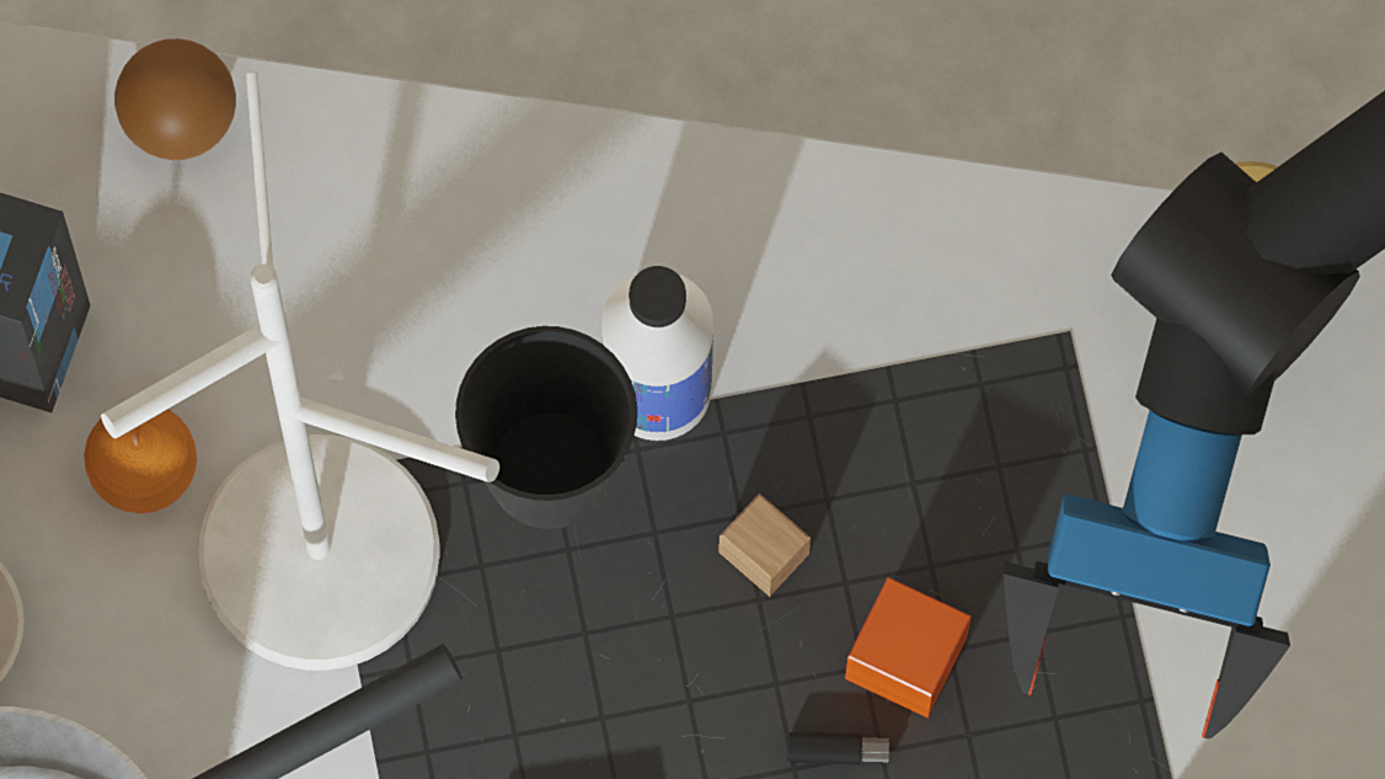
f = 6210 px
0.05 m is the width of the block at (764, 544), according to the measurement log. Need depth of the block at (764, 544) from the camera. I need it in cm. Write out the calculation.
Actual size = 5.0 cm (as stated)
Opposite edges: (735, 519), (794, 570)
Size in the image = √((794 − 735)² + (570 − 519)²) = 78 px
Depth = focal length × actual size ÷ size in the image = 6210 × 5.0 ÷ 78 = 398.1 cm
